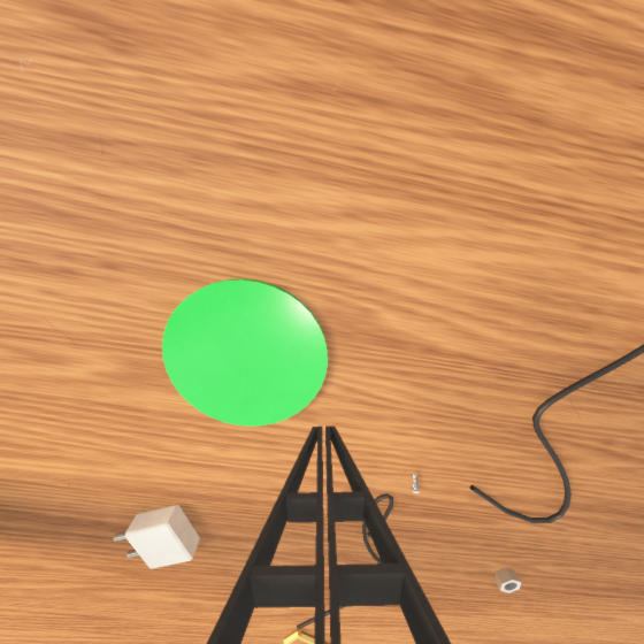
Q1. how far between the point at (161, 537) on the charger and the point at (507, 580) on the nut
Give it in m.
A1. 0.274 meters.

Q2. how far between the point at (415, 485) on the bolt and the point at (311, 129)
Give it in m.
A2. 0.222 meters.

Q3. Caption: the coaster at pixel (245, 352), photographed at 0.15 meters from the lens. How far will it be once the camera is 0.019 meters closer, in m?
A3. 0.131 meters.

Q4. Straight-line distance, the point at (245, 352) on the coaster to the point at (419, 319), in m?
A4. 0.096 meters.

